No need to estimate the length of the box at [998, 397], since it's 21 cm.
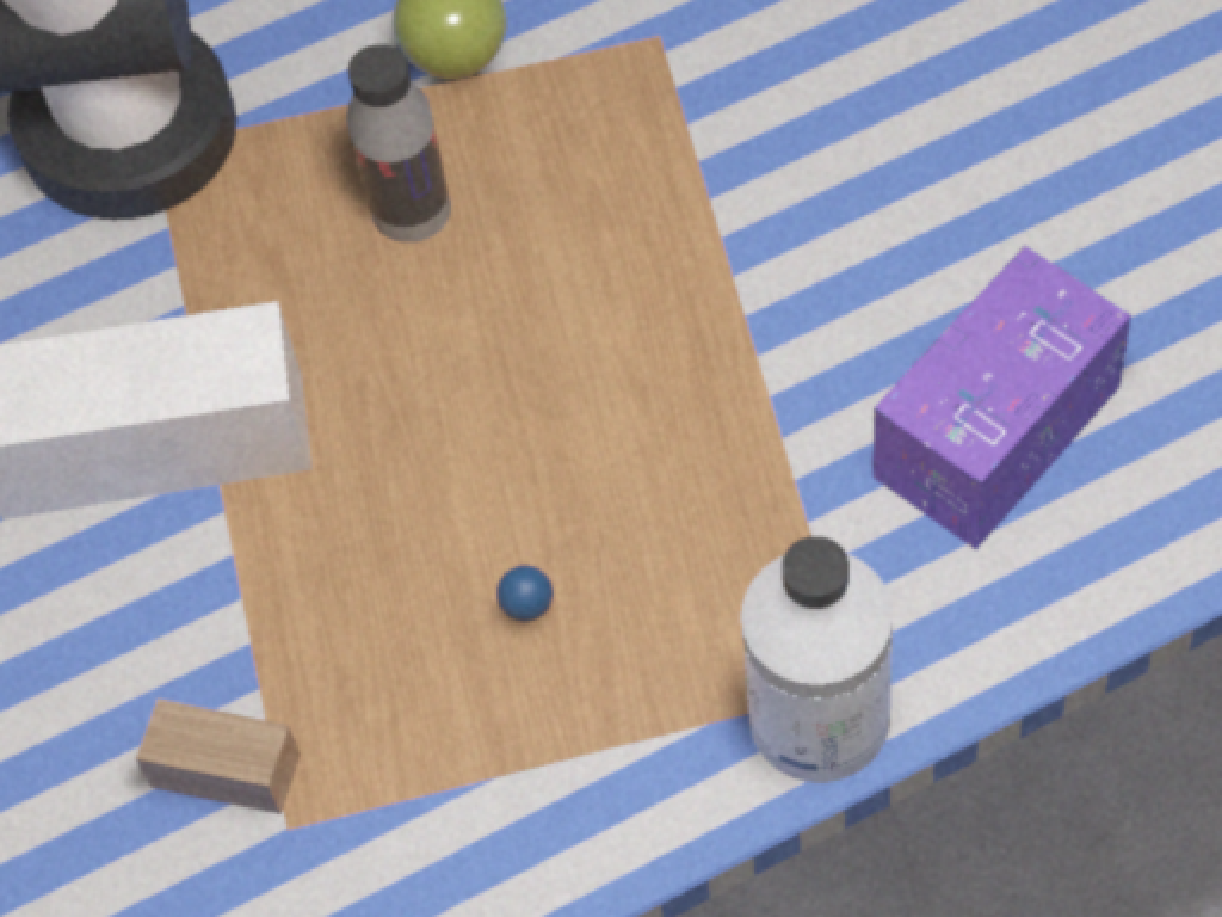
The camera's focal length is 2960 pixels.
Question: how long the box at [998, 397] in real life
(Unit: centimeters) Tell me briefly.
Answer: Using the given value, 21 cm.

